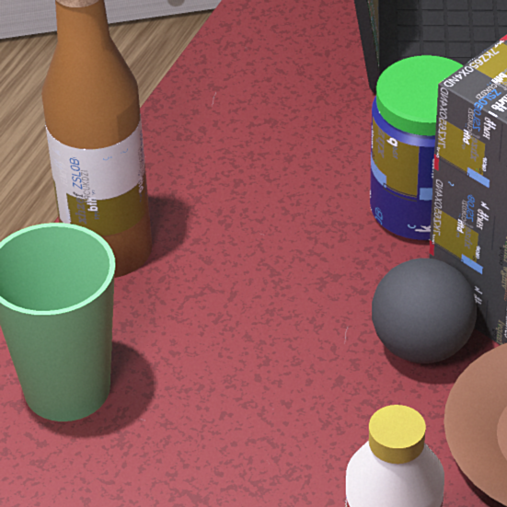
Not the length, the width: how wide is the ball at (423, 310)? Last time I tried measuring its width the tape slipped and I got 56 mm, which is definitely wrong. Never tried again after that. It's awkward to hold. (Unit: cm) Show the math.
Distance from the camera ~ 122.0 cm
Endpoints: (372, 310), (476, 310)
Size in the image = 476 - 372 = 104 px
Focal length ~ 1950 px
True size = distance from the camera * size in the image / focal length = 122.0 * 104 / 1950 = 6.5 cm
